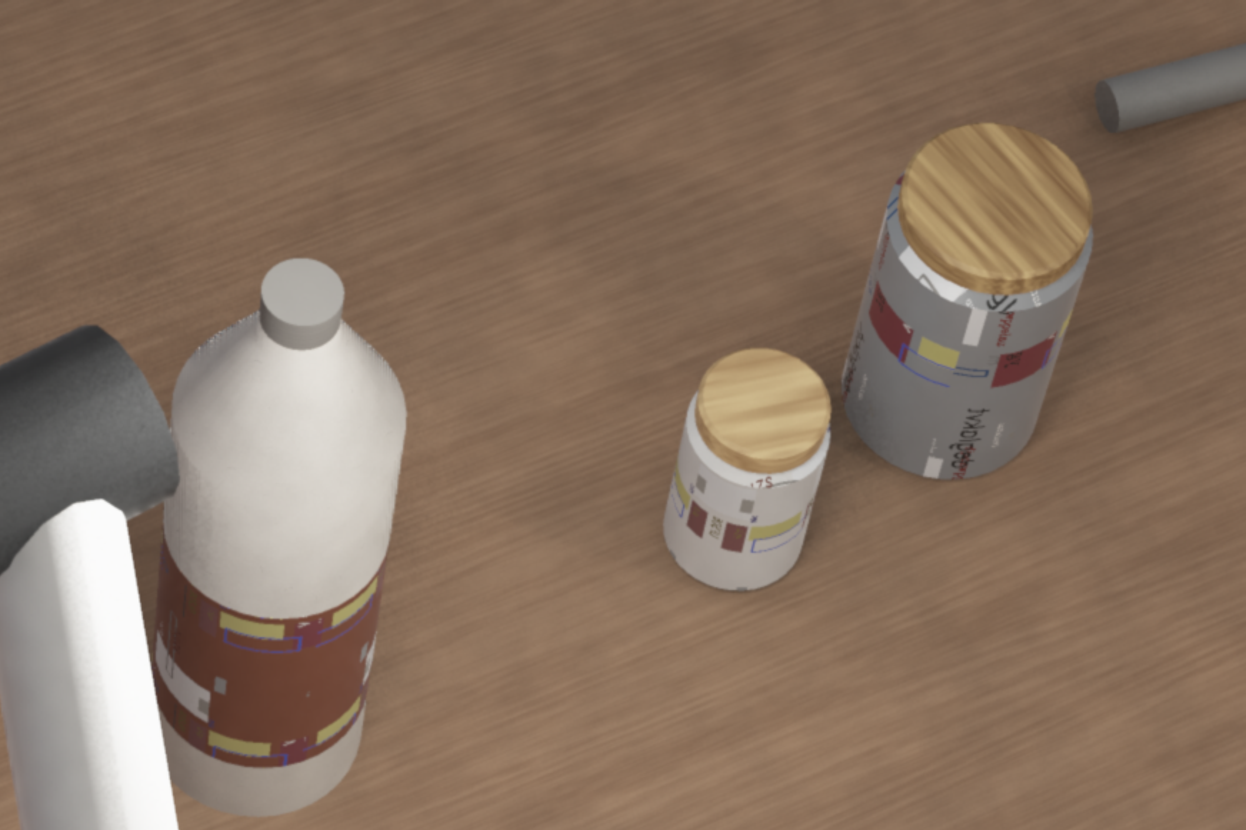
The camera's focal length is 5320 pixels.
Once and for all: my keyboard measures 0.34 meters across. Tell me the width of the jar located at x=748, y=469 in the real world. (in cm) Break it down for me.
Depth ≈ 219.9 cm
Edge pixels: (679, 453), (817, 484)
Size in pixels = √((817 − 679)² + (484 − 453)²) = 141 px
Real size = depth × size in pixels ÷ focal length = 219.9 × 141 ÷ 5320 = 5.8 cm
